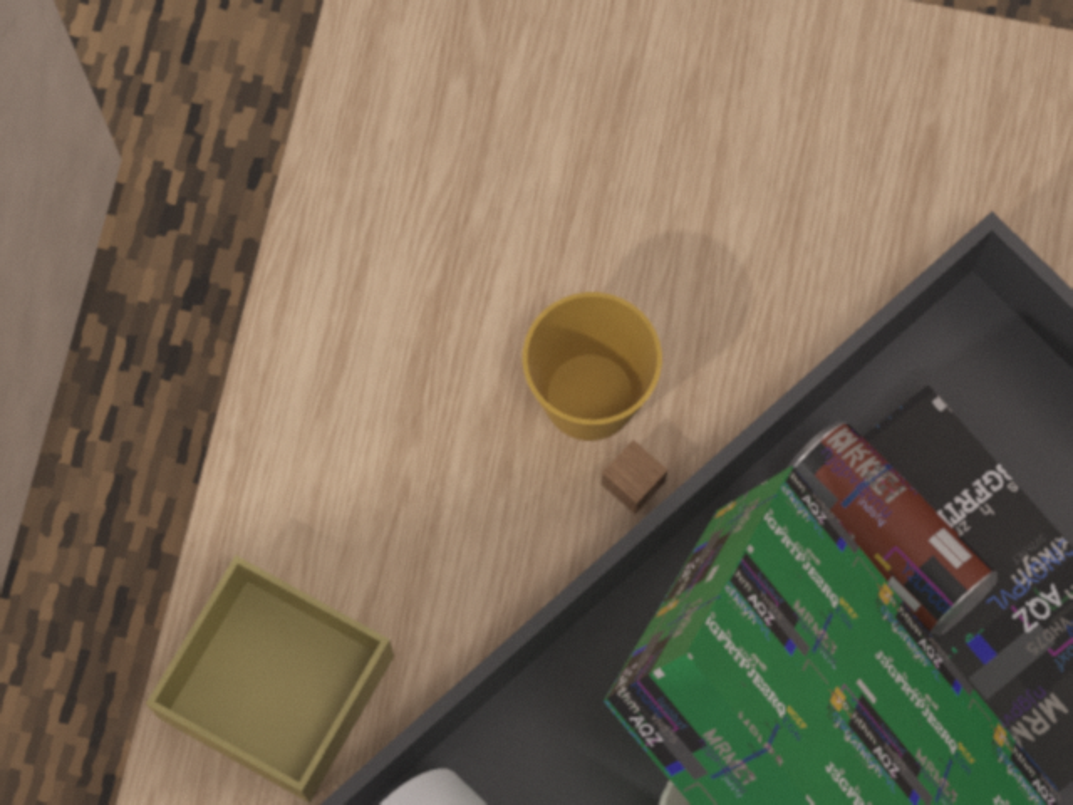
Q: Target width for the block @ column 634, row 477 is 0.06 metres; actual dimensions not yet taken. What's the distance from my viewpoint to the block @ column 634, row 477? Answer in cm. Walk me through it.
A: Real span ≈ 3.2 cm
Edge pixels: (615, 460), (654, 494)
Span in the image = √((654 - 615)² + (494 - 460)²) = 52 px
Focal length ≈ 2420 px
Depth = focal length · real span / span in the image = 2420 · 3.2 / 52 = 148.9 cm
